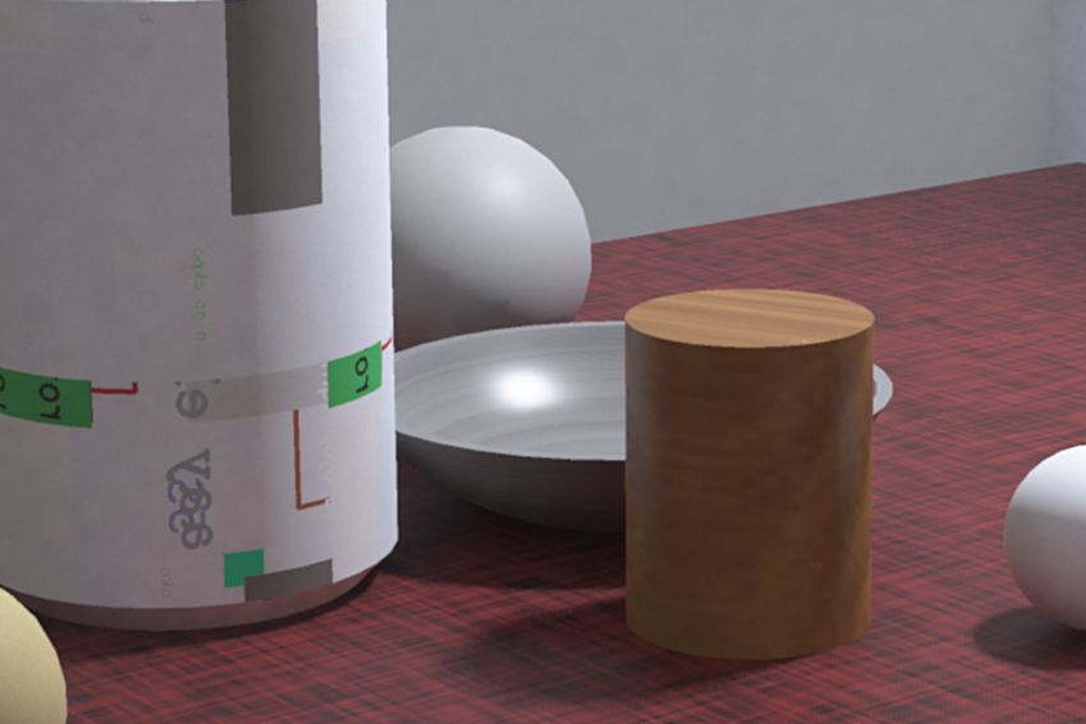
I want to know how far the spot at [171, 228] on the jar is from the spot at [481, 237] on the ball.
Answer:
Around 0.155 m.
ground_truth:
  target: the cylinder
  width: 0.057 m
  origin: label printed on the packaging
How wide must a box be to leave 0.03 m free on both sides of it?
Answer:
0.117 m.
